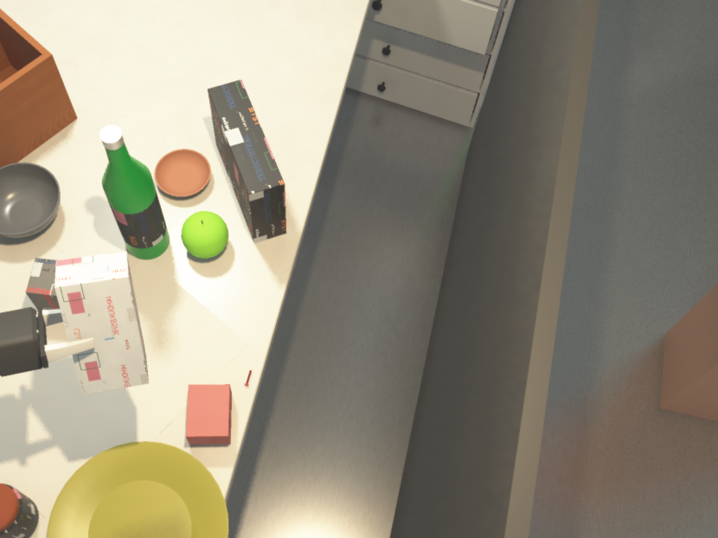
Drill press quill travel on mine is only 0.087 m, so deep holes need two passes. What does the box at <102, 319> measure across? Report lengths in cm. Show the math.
Depth ≈ 98.5 cm
Edge pixels: (66, 329), (137, 315)
Span in pixels = √((137 − 66)² + (329 − 315)²) = 72 px
Focal length ≈ 810 px
Actual span = depth × span in pixels ÷ focal length = 98.5 × 72 ÷ 810 = 8.8 cm
